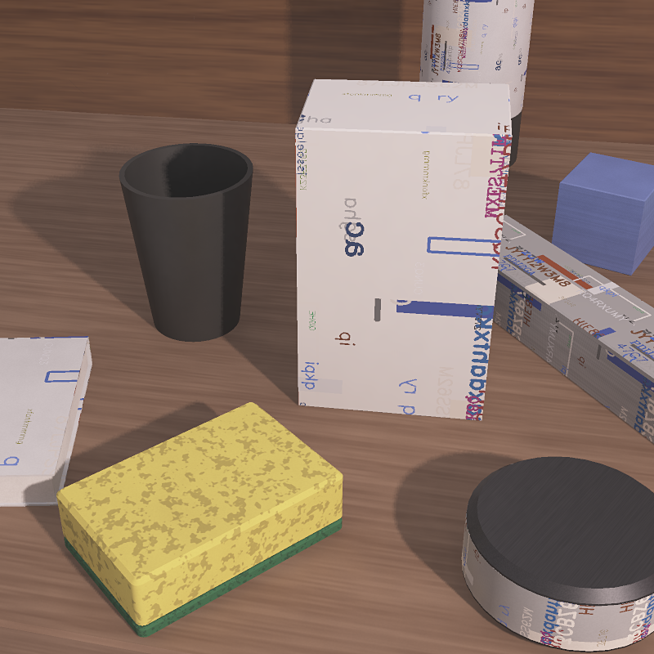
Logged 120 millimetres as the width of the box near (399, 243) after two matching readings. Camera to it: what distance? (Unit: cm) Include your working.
True size ≈ 12.0 cm (from the question)
Edge pixels: (297, 247), (499, 252)
Size in the image = √((499 - 297)² + (252 - 247)²) = 202 px
Focal length ≈ 1070 px
Depth = focal length × true size / size in the image = 1070 × 12.0 / 202 = 63.6 cm
